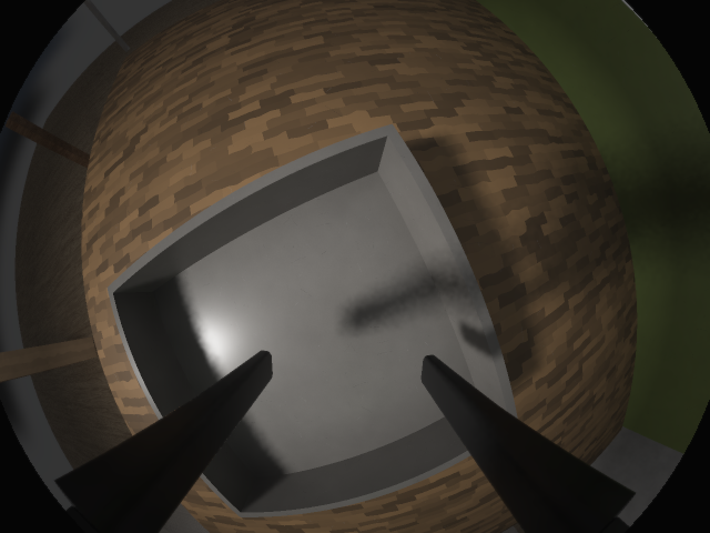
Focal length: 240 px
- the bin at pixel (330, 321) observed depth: 16.6cm
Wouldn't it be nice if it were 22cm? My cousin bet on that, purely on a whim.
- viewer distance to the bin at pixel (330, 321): 16.6cm
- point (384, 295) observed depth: 16.8cm
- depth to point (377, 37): 19.1cm
